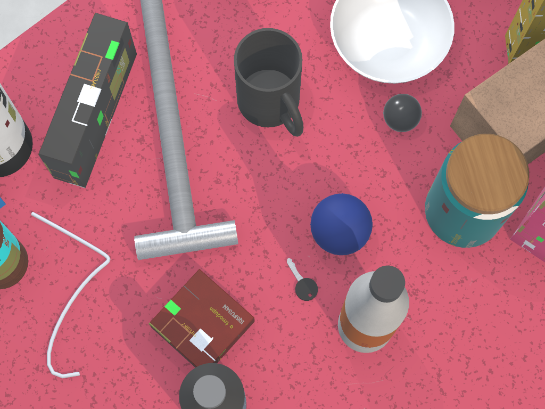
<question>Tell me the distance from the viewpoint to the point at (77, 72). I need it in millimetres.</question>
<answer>1156 mm.</answer>
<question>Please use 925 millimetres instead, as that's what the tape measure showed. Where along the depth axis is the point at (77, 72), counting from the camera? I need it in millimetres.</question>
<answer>925 mm.</answer>
